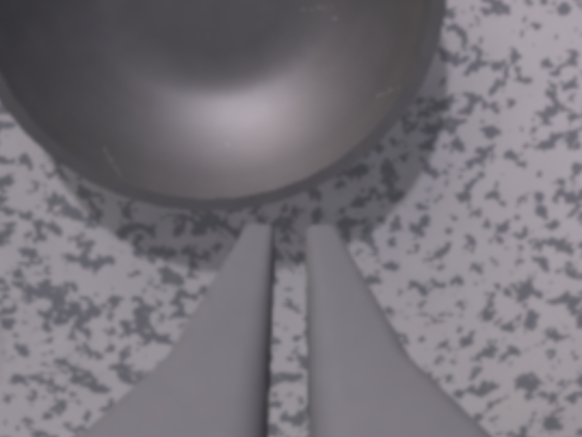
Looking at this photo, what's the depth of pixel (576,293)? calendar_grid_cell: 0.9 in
9 in.
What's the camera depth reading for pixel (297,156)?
7.2 in.
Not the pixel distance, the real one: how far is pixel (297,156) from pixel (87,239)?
2.4 in.
